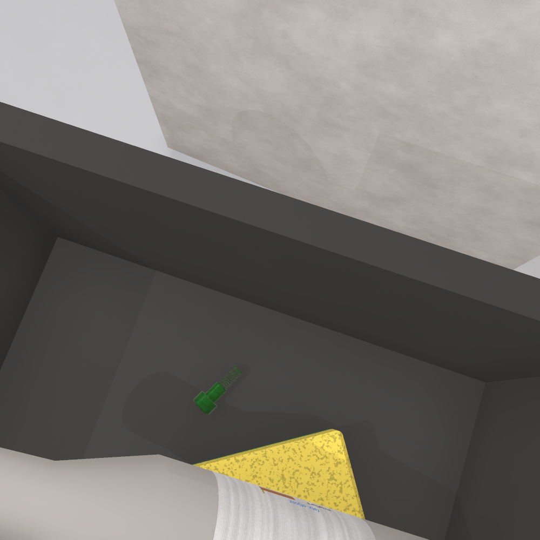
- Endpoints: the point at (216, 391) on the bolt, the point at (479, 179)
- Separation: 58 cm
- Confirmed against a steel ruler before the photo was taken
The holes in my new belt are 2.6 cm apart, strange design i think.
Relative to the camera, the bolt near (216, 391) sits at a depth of 35 cm.
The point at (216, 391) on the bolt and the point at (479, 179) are 58 cm apart.
